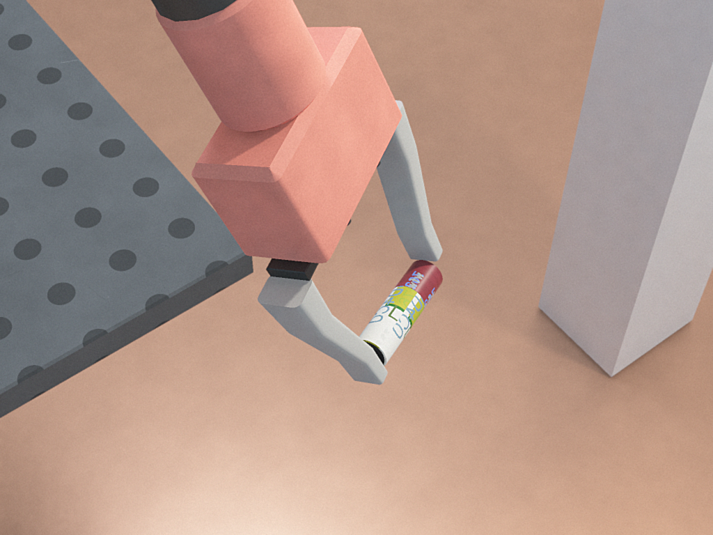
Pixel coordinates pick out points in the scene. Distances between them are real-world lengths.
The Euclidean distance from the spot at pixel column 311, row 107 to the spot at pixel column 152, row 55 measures 196.9 cm.
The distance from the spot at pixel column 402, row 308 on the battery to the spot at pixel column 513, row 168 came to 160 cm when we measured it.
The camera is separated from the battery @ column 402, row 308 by 58.8 cm.
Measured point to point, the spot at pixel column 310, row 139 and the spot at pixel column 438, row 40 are 191.7 cm apart.
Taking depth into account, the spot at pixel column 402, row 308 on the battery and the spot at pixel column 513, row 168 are 160 cm apart.
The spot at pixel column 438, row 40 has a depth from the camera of 235.2 cm.
